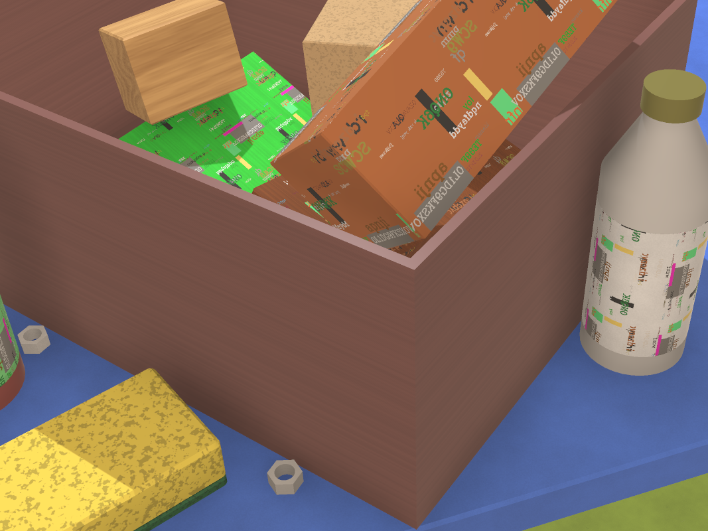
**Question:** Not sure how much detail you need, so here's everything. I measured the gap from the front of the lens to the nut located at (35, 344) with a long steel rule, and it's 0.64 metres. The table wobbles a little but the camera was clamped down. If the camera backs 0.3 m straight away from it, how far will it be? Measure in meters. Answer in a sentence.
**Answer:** That would be 0.94 m.

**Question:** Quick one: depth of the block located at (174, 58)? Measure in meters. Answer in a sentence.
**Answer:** The distance from the camera to the block located at (174, 58) is 0.683 m.

